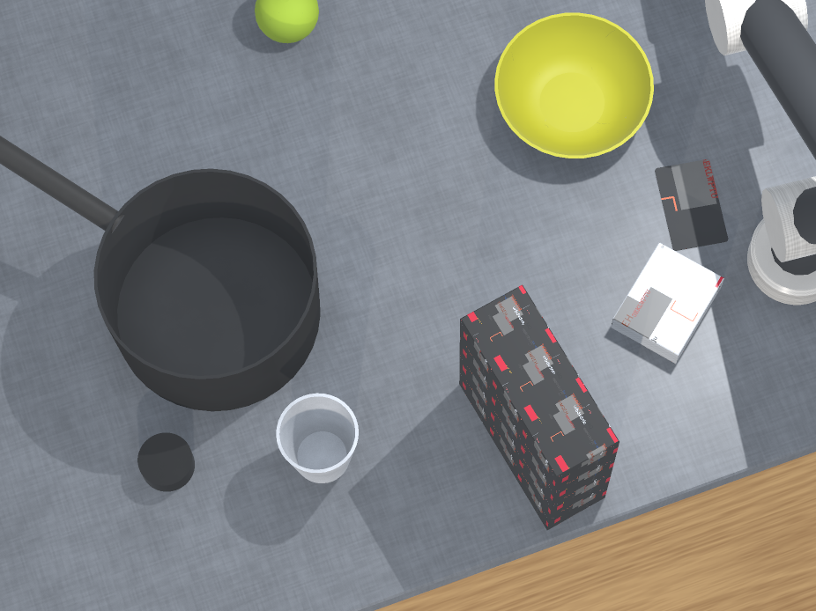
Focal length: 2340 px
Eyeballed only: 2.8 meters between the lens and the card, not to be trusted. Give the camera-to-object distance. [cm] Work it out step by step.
Real size ≈ 8.5 cm
Edges: (681, 164), (701, 246)
Size in pixels = √((701 - 681)² + (246 - 164)²) = 84 px
Distance from the camera = focal length × real size / size in pixels = 2340 × 8.5 / 84 = 236.8 cm
